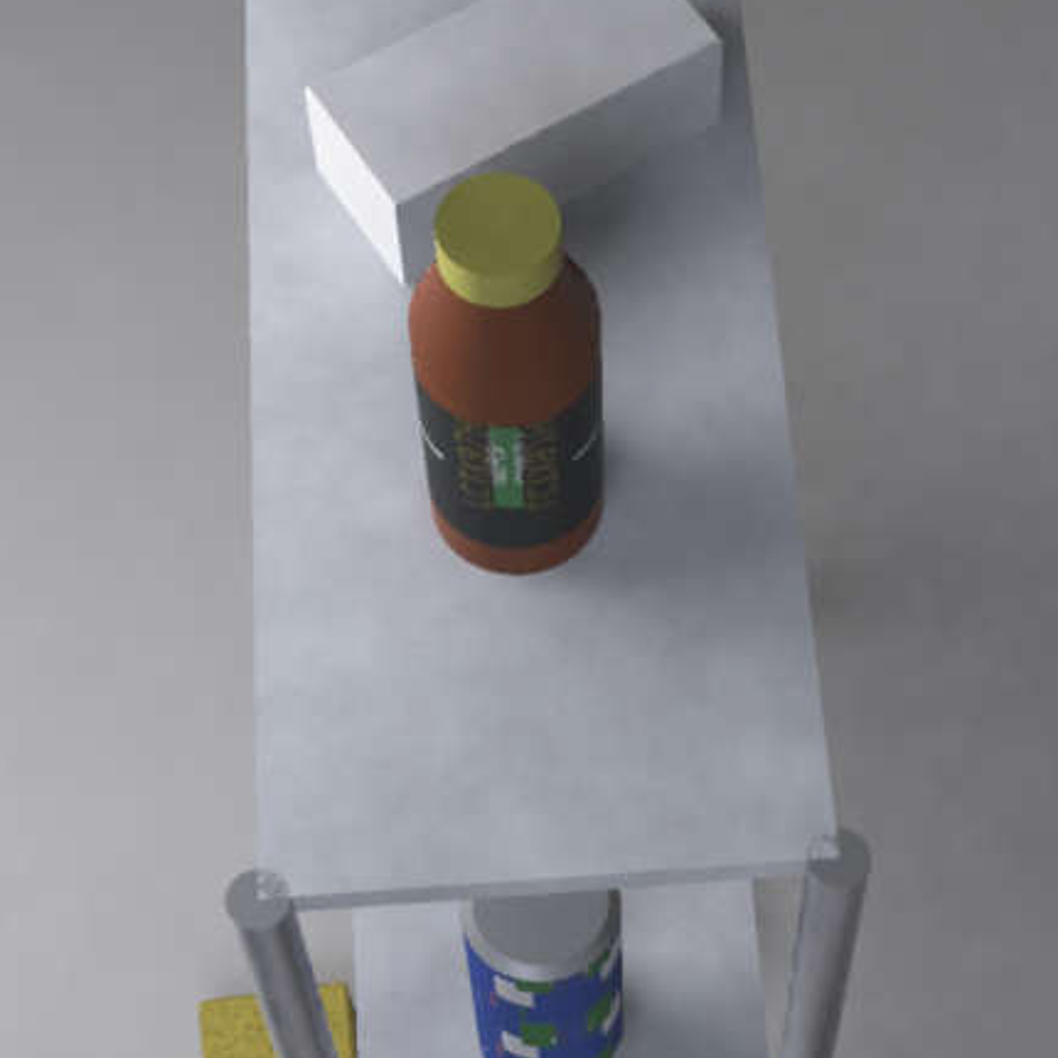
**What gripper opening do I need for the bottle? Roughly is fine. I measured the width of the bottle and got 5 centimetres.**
5 centimetres.

